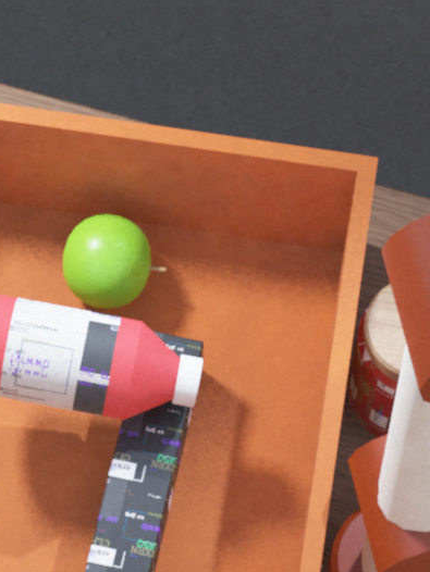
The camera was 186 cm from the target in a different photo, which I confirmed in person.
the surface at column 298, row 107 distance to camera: 216 cm
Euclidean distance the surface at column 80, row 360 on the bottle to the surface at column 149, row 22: 65 cm
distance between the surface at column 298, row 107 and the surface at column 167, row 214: 54 cm
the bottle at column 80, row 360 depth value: 151 cm
